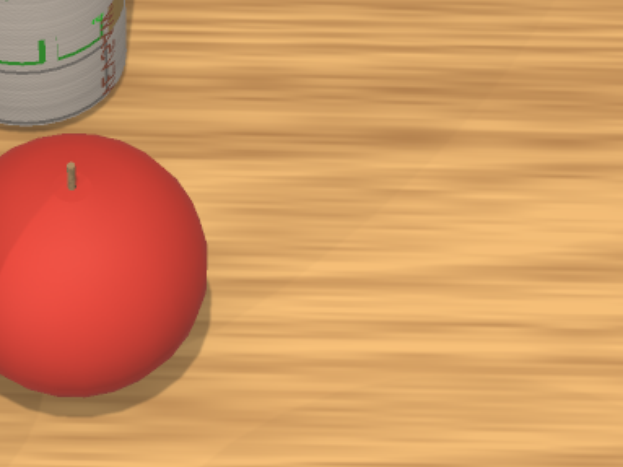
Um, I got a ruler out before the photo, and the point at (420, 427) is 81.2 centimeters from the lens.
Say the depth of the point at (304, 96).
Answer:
around 88.9 centimeters
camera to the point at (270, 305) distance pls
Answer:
around 83.7 centimeters
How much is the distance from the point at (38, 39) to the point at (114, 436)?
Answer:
around 12.3 centimeters
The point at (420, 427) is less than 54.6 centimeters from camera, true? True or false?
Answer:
false
